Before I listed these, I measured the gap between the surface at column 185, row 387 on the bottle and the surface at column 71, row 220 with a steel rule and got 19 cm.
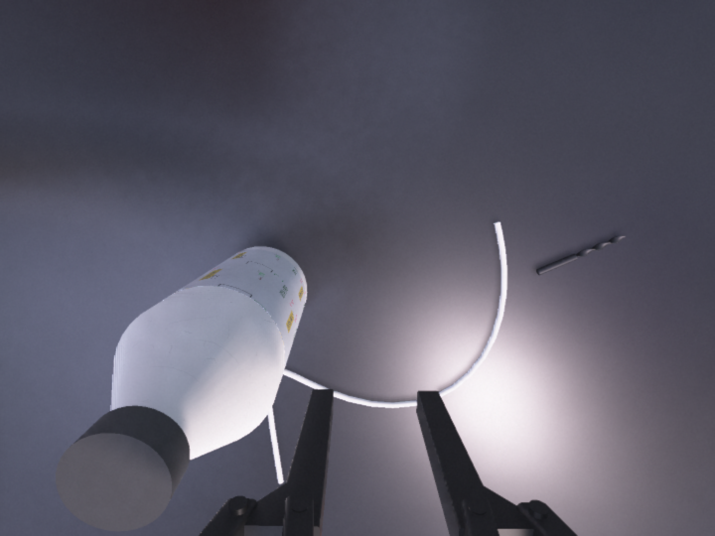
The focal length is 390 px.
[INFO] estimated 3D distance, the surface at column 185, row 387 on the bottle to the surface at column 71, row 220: 19 cm
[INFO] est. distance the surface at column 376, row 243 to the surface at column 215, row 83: 13.1 cm
